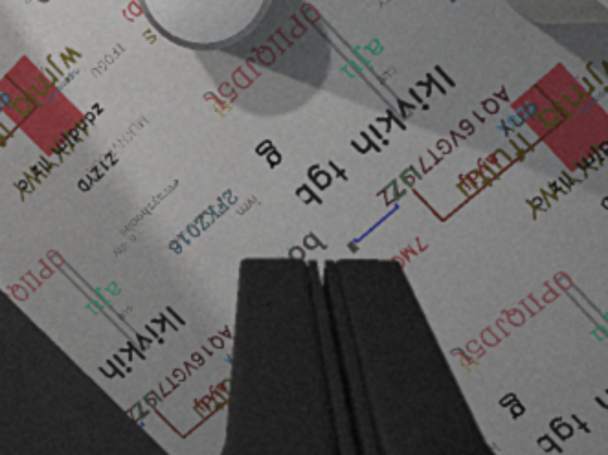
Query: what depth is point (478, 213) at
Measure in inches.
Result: 18.8 in
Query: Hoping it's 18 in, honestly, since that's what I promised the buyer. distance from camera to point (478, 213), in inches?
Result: 18.8 in
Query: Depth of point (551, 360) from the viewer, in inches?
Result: 20.3 in
